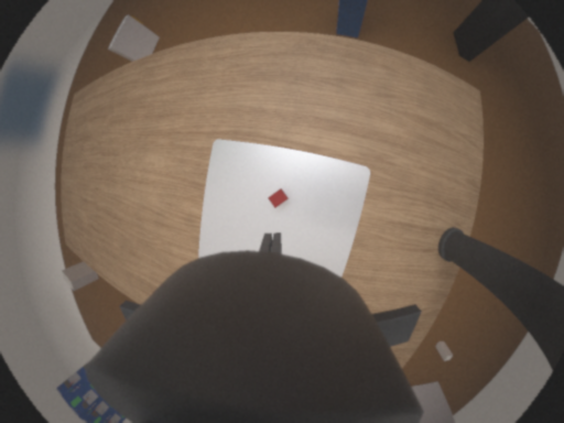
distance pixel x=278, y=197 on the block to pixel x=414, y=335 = 23in
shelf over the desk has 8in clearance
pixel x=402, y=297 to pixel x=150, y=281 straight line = 31in
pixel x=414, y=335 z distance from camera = 17in
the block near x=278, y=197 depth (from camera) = 16in
